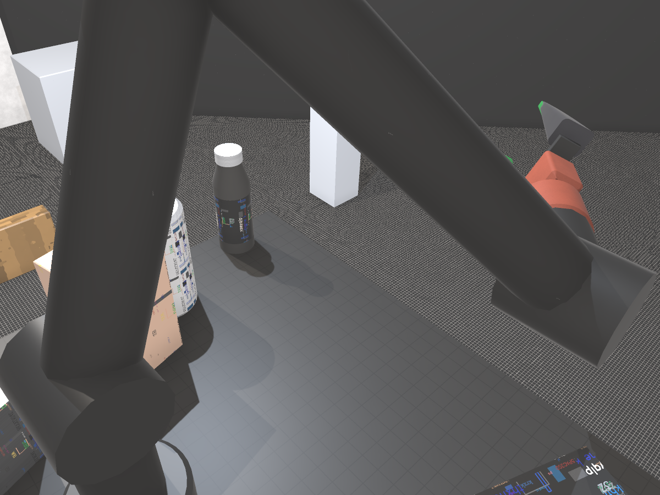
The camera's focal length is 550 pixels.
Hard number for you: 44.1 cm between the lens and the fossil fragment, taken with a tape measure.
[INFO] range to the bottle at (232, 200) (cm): 61.8
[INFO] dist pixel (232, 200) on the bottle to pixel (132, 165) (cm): 37
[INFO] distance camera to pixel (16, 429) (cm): 42
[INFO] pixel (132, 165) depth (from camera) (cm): 24.9
